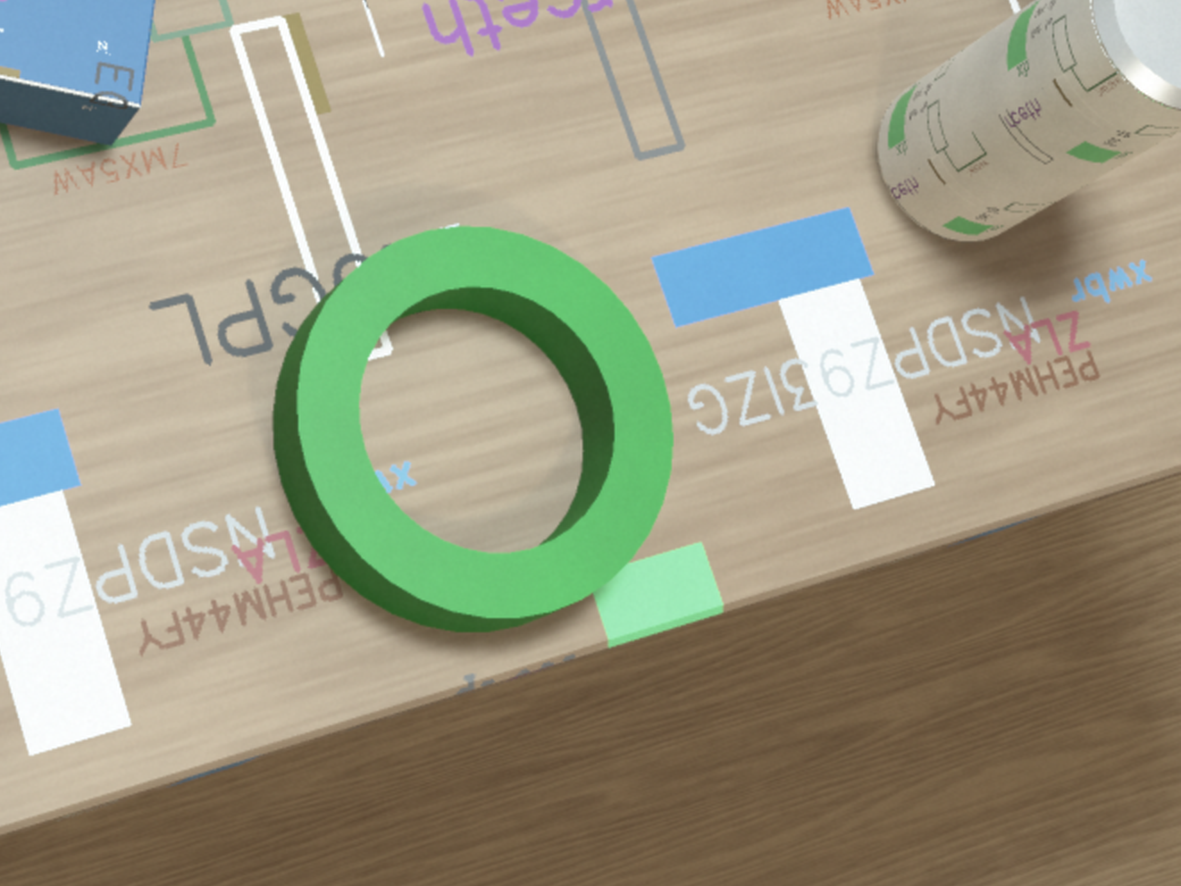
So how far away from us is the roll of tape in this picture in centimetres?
85.9
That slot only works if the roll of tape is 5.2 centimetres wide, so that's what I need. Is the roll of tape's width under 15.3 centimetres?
yep
